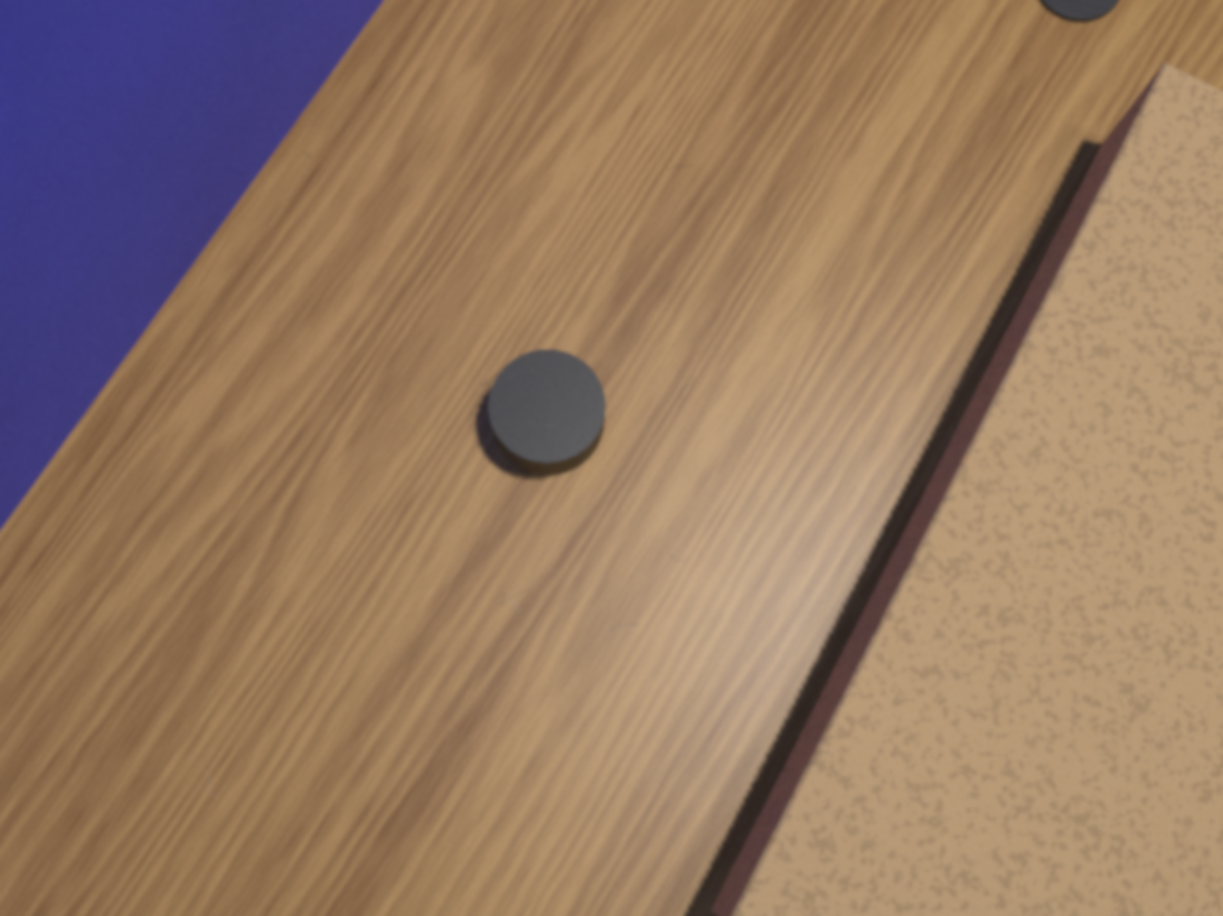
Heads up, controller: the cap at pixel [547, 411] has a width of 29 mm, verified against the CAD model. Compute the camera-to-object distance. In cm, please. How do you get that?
Physical size ≈ 2.9 cm (your figure)
Endpoints: (490, 412), (604, 412)
Size in pixels = 604 - 490 = 114 px
Focal length ≈ 1530 px
Depth = focal length * physical size / size in pixels = 1530 * 2.9 / 114 = 38.9 cm
